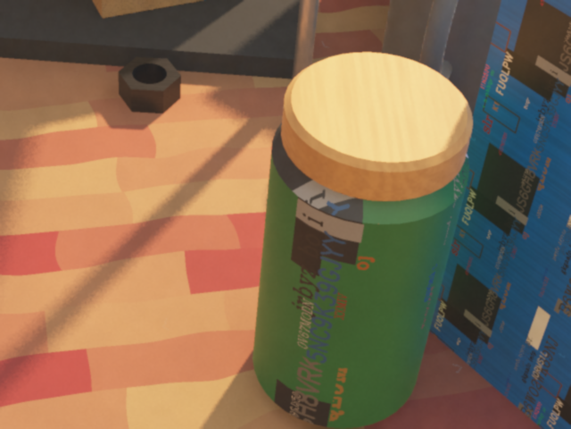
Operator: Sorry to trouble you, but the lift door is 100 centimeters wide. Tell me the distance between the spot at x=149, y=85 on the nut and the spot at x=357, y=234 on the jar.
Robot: approx. 21.7 centimeters
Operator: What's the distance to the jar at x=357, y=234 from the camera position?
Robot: approx. 32.3 centimeters
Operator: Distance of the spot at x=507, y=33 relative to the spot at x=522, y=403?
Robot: approx. 14.4 centimeters
